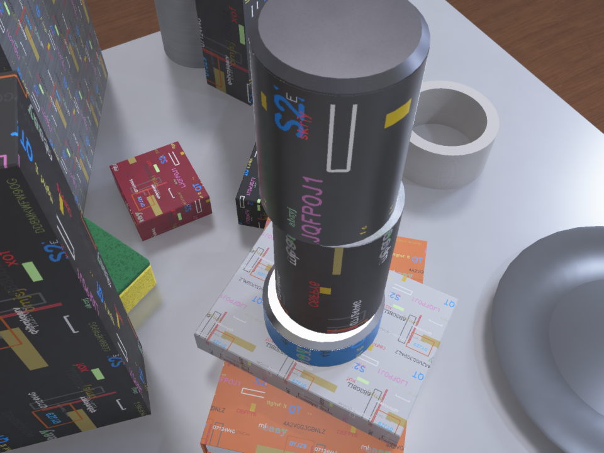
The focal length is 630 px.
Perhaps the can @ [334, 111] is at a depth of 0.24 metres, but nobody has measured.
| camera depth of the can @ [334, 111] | 0.244 metres |
